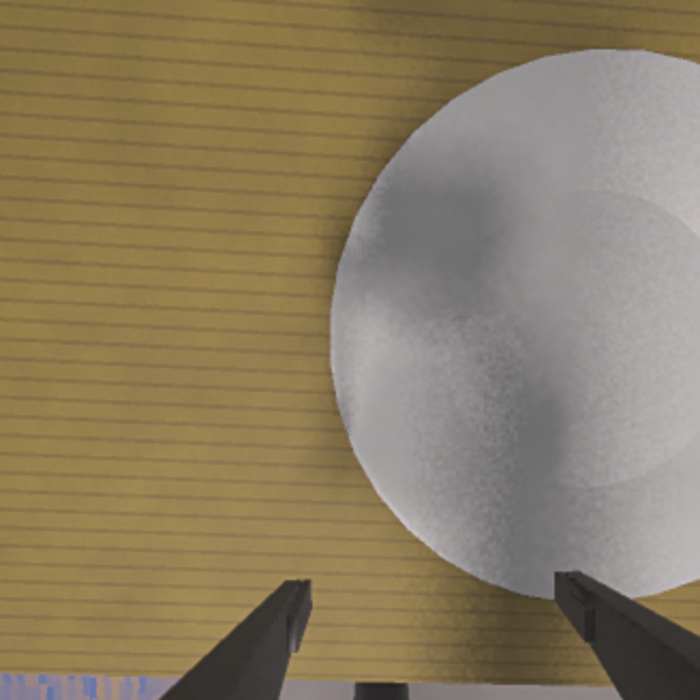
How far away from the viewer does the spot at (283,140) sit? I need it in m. Roughly 0.211 metres.
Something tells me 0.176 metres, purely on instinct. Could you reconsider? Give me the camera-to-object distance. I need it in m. Maybe 0.211 metres.
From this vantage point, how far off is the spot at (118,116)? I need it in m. Roughly 0.217 metres.
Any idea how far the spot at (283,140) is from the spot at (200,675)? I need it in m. Looks like 0.198 metres.
